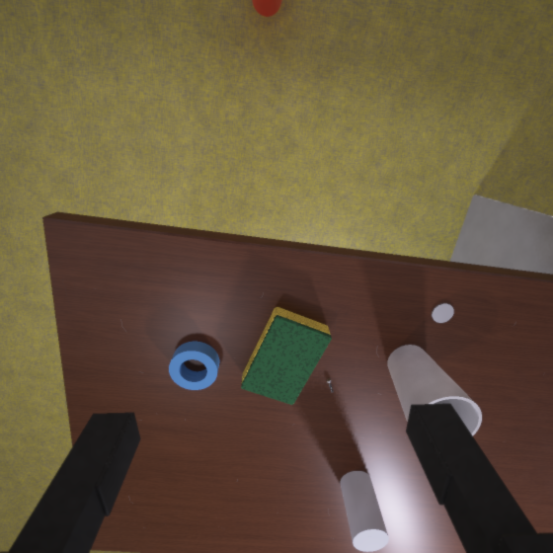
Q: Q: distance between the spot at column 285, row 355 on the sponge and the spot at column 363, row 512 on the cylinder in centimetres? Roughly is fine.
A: 25 centimeters.
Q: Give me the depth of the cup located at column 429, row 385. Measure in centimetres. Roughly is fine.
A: 33 centimeters.
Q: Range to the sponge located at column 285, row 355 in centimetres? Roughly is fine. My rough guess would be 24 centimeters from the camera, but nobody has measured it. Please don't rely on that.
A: 37 centimeters.
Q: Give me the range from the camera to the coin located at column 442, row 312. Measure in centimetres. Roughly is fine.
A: 38 centimeters.
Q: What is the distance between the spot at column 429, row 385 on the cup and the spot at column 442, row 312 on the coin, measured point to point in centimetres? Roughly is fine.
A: 10 centimeters.
